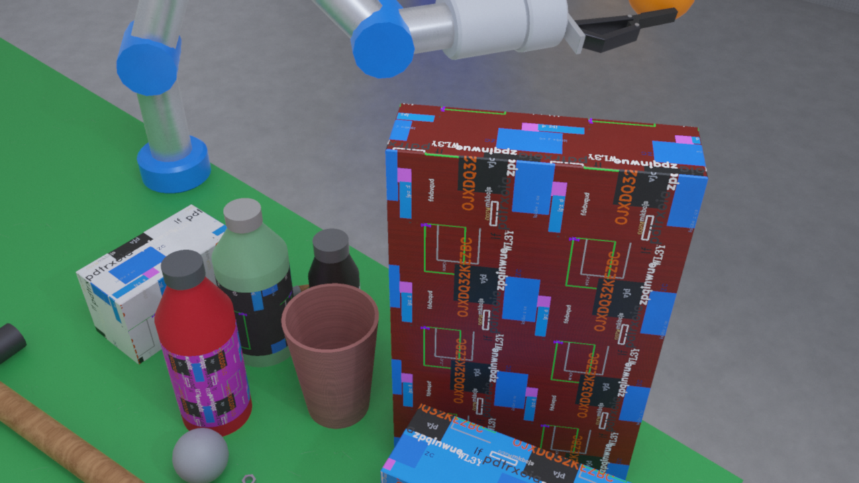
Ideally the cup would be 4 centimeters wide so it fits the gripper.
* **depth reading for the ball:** 64 centimeters
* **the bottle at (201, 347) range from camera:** 63 centimeters
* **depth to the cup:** 64 centimeters
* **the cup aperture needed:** 7 centimeters
